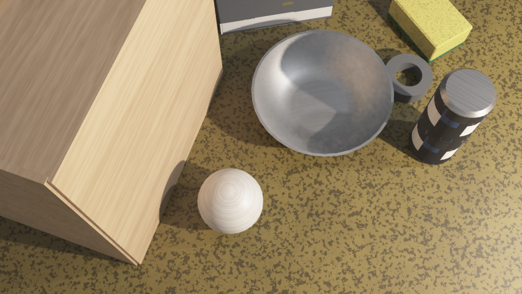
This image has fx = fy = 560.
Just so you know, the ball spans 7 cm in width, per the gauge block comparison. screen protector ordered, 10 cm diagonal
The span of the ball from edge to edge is 7 cm.
